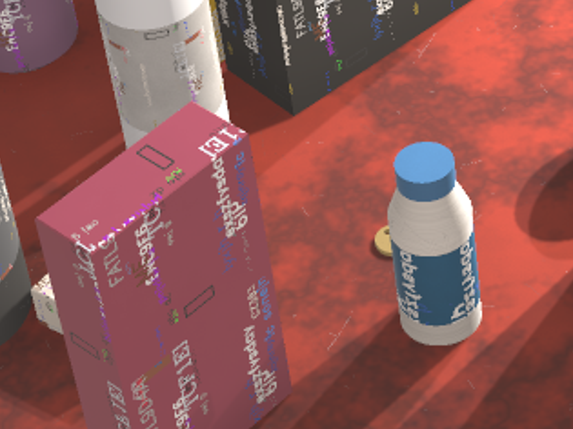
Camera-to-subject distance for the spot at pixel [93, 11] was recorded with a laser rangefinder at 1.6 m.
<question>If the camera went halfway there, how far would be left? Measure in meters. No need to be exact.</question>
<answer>That would be 0.8 m.</answer>
